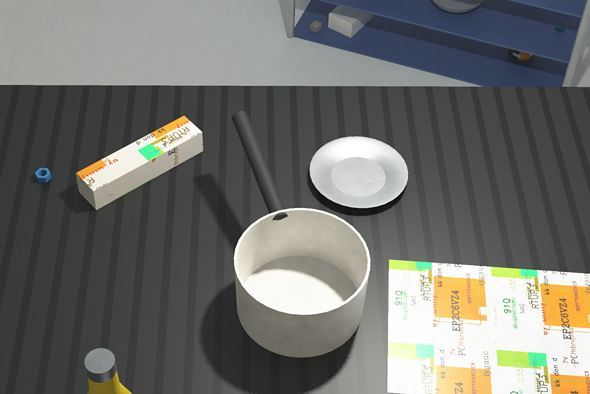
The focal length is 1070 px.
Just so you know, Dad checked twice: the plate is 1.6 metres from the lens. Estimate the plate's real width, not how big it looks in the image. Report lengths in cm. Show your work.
Depth = 160.0 cm, as given
Opposite edges: (309, 172), (407, 172)
Apparent span = 407 - 309 = 98 px
Physical span = depth * apparent span / focal length = 160.0 * 98 / 1070 = 14.7 cm
